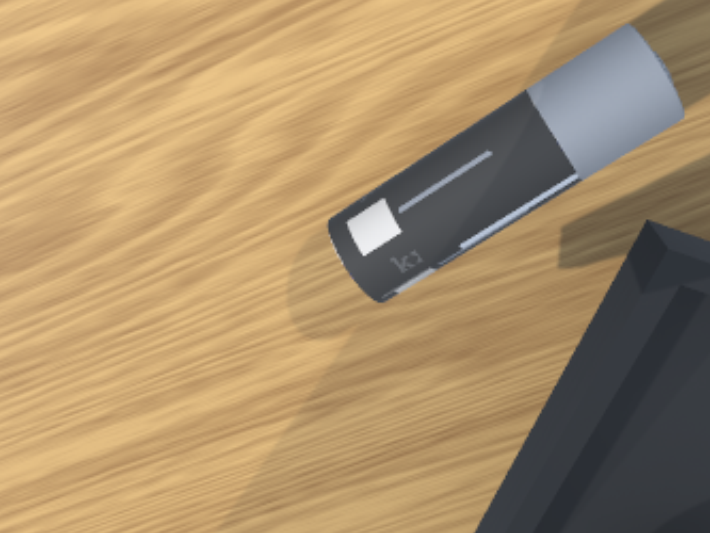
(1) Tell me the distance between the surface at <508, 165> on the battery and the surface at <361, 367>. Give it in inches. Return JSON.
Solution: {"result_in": 2.7}
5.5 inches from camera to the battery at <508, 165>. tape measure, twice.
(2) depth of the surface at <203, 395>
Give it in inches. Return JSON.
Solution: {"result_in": 7.3}
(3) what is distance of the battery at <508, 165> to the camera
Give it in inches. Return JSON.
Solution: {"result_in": 5.5}
